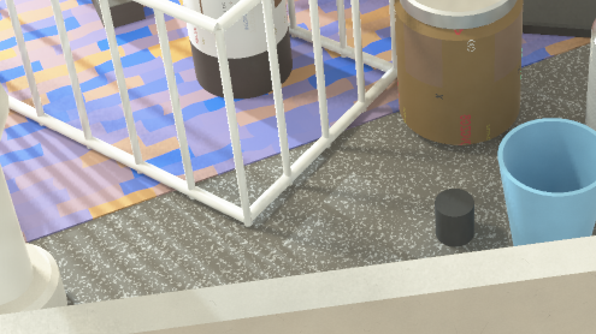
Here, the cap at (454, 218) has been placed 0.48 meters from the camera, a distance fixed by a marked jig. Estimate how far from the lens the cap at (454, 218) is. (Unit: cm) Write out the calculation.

Distance: about 48.0 cm, as given
There's nothing to calculate: the depth is 48.0 cm.
